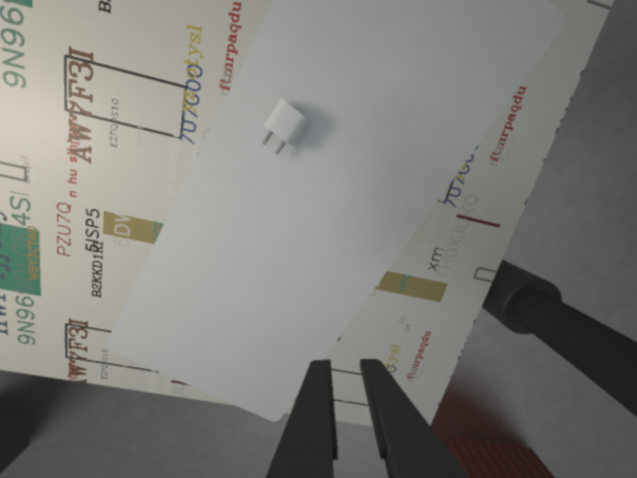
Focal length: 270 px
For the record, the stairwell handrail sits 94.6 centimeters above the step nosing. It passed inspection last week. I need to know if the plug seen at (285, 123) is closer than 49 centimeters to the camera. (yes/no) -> Yes.
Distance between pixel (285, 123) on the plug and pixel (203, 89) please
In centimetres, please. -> 10.9 centimeters.
